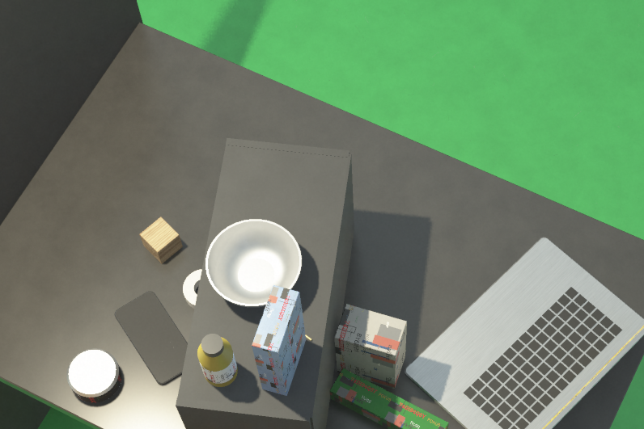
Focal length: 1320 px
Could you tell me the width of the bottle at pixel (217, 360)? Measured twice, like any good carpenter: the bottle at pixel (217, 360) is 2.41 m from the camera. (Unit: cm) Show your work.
Depth ~ 241.0 cm (from the question)
Endpoints: (200, 365), (233, 354)
Apparent size = sqrt((233 - 200)**2 + (365 - 354)**2) = 35 px
Real size = depth * apparent size / focal length = 241.0 * 35 / 1320 = 6.4 cm
